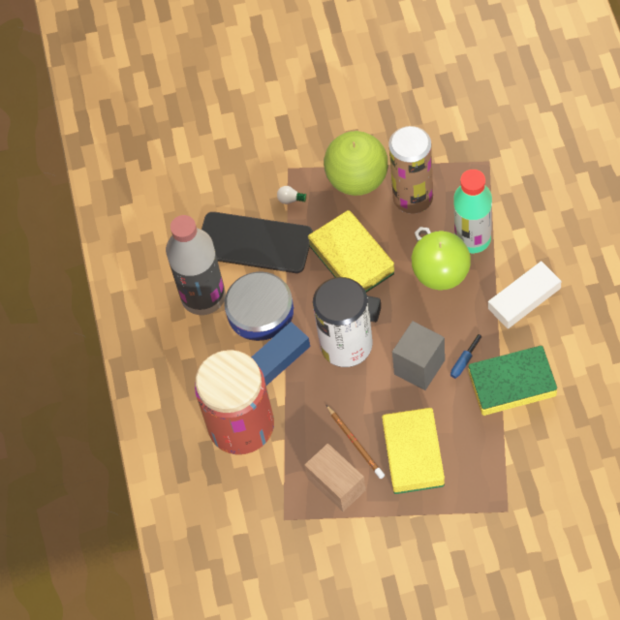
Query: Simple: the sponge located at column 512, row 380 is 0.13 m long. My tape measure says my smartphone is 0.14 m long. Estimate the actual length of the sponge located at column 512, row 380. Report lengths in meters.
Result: 0.13 m
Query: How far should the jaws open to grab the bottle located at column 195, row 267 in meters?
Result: 0.07 m
